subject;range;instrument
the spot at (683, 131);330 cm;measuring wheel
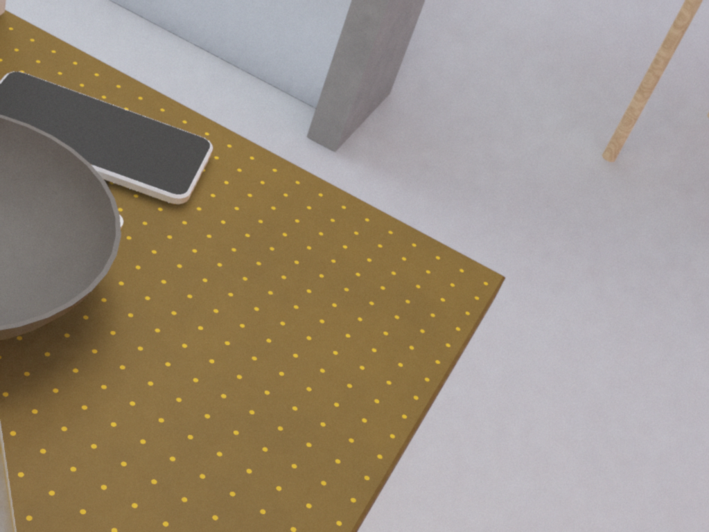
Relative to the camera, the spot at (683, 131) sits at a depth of 330 cm.
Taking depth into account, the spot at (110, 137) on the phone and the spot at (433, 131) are 189.3 cm apart.
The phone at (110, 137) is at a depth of 110.6 cm.
